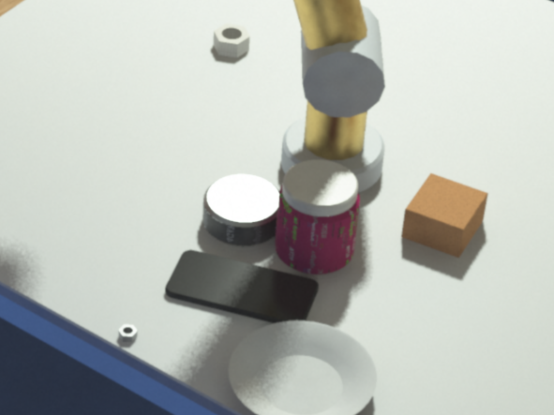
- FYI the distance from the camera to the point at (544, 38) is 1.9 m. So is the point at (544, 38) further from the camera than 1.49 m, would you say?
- Yes.
